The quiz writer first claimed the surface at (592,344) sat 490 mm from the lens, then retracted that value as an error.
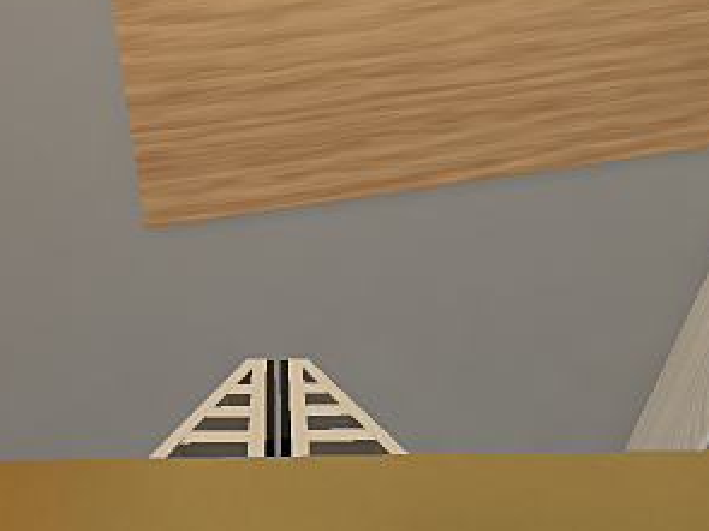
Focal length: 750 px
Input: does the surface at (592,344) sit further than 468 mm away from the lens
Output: No.
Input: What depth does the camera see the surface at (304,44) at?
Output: 363 mm.
